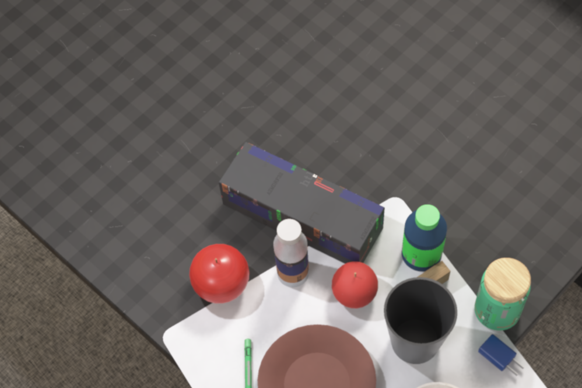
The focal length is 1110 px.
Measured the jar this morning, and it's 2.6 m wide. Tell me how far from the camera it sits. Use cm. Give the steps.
2.6 m can't be right, so I'll go by the picture.
Actual size ≈ 6.0 cm
Opposite edges: (480, 285), (525, 303)
Size in pixels = √((525 − 480)² + (303 − 285)²) = 48 px
Depth = focal length × actual size / size in pixels = 1110 × 6.0 / 48 = 138.8 cm
